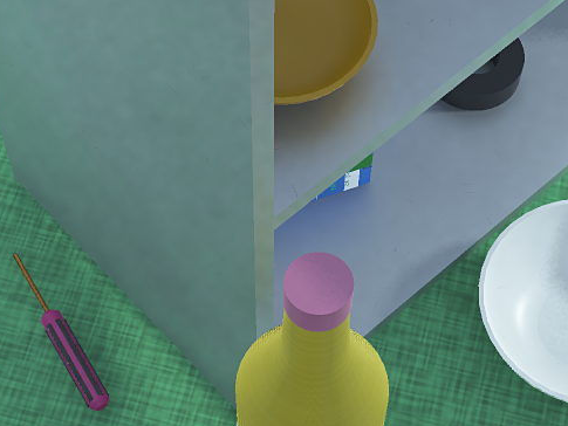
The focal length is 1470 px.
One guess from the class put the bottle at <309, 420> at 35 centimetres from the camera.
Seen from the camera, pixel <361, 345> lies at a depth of 70.2 centimetres.
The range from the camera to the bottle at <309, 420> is 69 centimetres.
